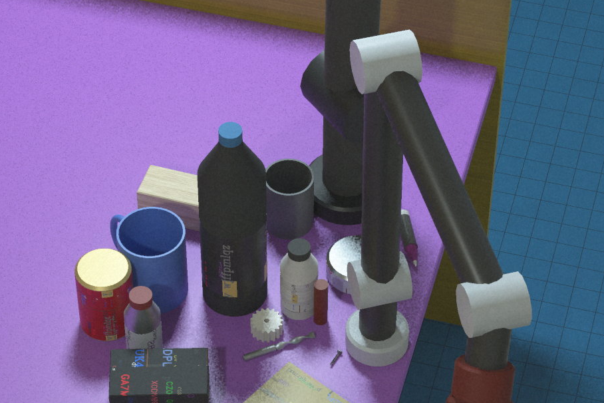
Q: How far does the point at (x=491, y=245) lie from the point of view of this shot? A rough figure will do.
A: Around 382 cm.
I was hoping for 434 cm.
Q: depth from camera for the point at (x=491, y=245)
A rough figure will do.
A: Around 382 cm.
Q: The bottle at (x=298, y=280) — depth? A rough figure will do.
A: Around 284 cm.
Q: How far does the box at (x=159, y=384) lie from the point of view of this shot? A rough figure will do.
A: Around 274 cm.
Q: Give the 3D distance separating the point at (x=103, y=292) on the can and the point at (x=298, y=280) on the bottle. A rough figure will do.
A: Around 26 cm.
